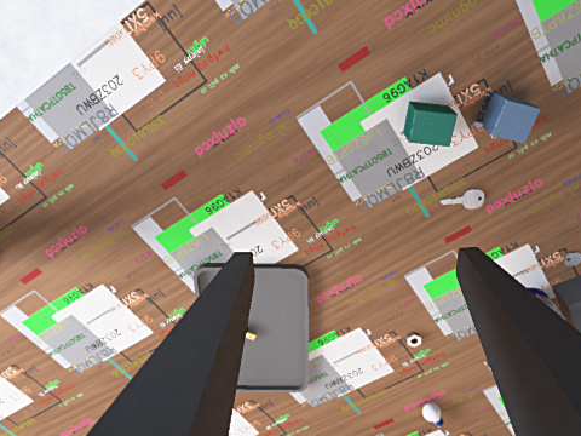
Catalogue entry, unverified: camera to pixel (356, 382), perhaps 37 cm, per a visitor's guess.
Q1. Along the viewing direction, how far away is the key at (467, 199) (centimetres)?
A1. around 47.2 cm

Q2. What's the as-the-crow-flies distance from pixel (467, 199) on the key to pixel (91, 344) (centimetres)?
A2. around 50.4 cm

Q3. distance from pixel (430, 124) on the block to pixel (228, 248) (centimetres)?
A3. around 26.4 cm

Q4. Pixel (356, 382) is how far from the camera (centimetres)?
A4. around 60.8 cm

